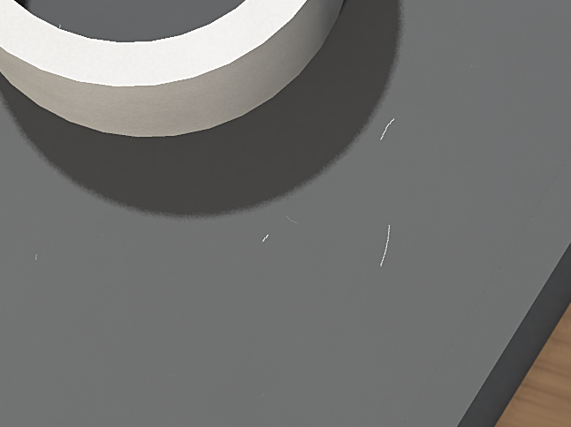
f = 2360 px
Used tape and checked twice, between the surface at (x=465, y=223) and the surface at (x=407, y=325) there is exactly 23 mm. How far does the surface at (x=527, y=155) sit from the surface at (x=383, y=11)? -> 40 mm
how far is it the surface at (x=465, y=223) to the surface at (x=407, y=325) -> 23 mm
